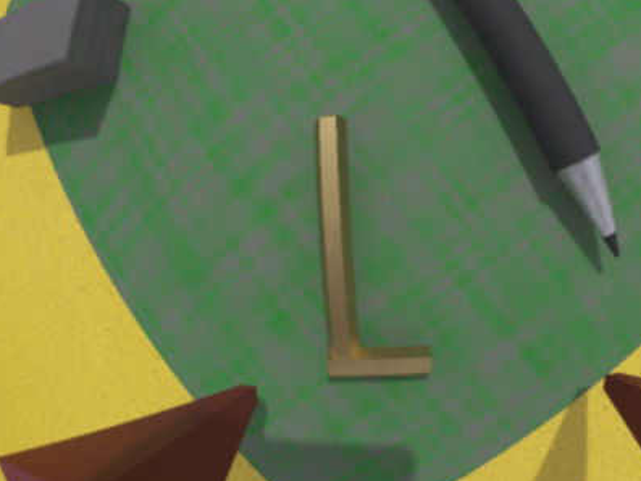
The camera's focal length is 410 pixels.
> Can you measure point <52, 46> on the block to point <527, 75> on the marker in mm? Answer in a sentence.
I get 155 mm.
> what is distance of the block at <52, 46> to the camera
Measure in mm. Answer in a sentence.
That's 113 mm.
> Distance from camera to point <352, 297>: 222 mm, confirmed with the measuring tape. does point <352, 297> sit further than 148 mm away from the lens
yes
